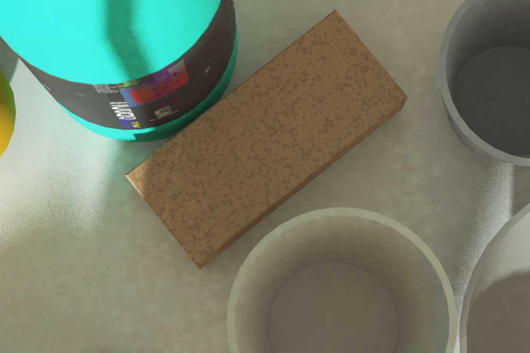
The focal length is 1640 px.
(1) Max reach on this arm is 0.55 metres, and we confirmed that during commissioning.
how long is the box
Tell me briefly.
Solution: 0.113 metres.
